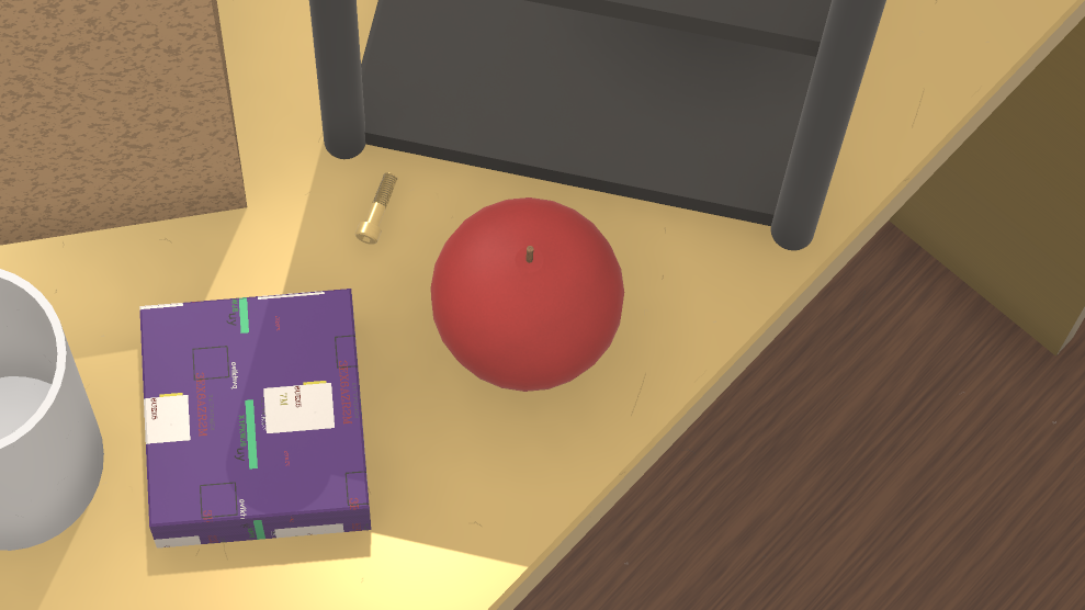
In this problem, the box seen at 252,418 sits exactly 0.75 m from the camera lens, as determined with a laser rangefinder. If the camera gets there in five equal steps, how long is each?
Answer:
0.15 m
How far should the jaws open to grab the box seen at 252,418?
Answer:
about 0.061 m
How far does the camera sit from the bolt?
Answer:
about 0.794 m
